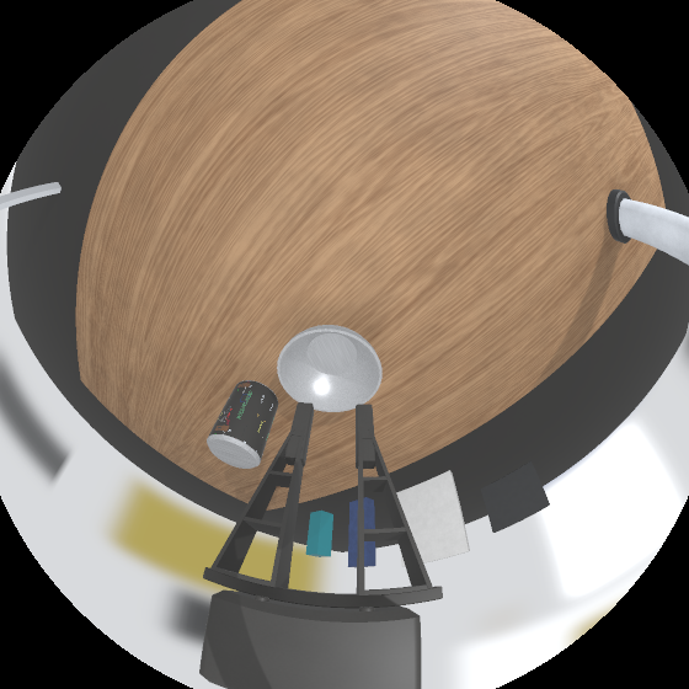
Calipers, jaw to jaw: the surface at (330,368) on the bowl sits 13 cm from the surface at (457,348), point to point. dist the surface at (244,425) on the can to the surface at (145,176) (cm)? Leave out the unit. 27.1
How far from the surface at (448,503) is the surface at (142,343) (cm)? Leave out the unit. 163
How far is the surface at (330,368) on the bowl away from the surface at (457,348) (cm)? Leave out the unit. 13
